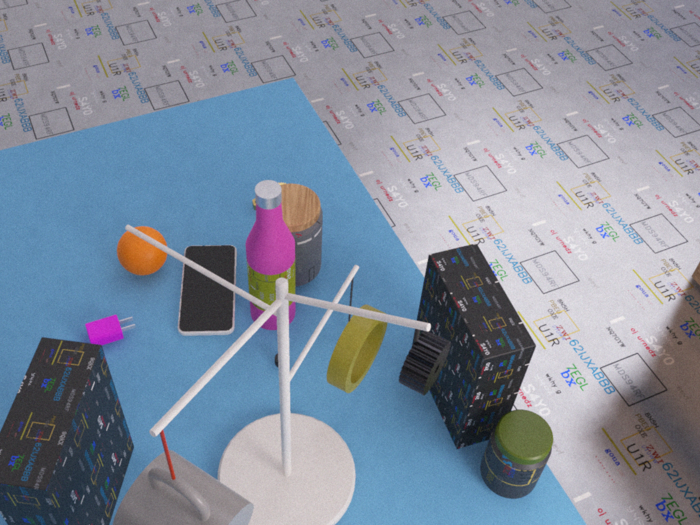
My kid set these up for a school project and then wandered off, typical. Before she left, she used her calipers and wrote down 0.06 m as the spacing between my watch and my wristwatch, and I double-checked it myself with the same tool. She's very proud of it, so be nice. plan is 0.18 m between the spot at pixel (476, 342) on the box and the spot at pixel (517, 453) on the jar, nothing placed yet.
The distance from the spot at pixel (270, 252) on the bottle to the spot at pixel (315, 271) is 0.16 m.
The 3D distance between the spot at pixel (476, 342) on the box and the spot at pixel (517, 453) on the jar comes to 0.13 m.
